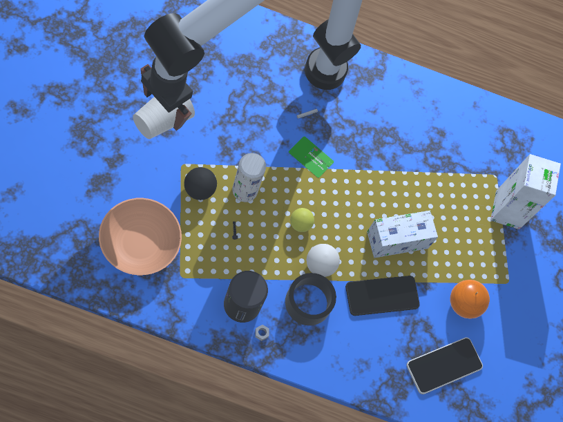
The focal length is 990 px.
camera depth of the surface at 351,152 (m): 2.13
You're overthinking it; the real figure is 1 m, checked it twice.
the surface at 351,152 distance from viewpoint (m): 1
